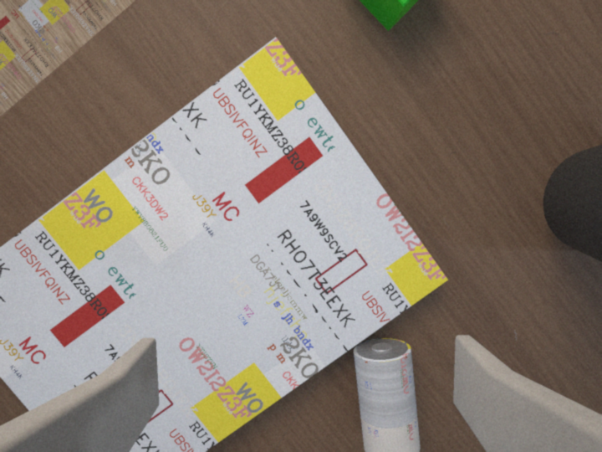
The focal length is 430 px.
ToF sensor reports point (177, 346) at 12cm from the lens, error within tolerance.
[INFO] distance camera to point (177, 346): 12cm
